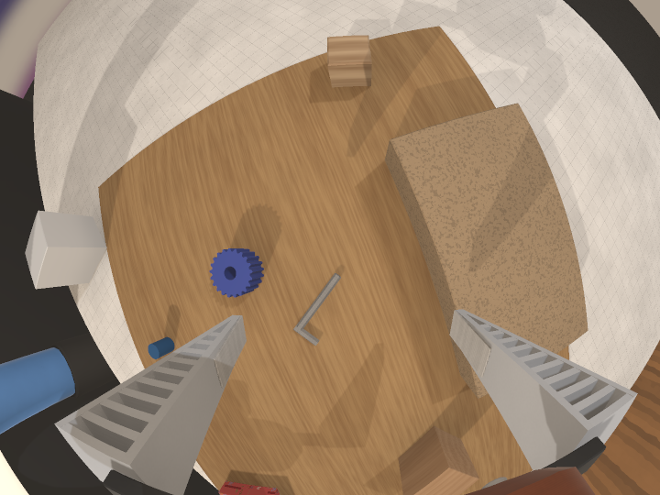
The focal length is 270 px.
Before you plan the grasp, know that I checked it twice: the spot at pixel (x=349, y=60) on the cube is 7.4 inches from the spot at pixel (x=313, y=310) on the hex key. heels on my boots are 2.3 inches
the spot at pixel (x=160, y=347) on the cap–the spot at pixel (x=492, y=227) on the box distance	10.9 inches
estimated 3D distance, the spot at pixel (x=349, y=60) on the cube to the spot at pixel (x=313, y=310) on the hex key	7.4 inches
